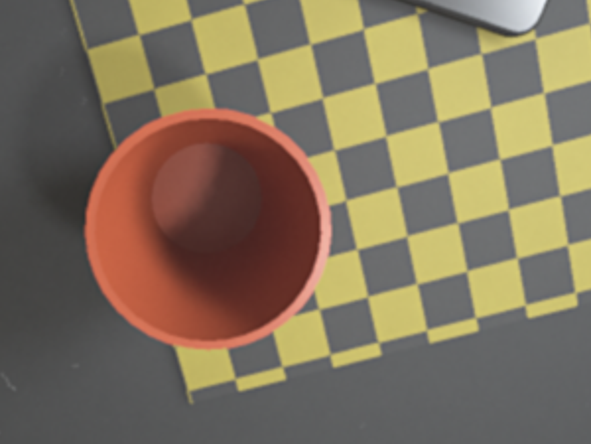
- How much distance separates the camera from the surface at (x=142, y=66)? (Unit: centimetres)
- 28.3 cm
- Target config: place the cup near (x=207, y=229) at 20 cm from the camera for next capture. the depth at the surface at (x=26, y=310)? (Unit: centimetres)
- 29.6 cm
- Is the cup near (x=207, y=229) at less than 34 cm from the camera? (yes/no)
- Yes
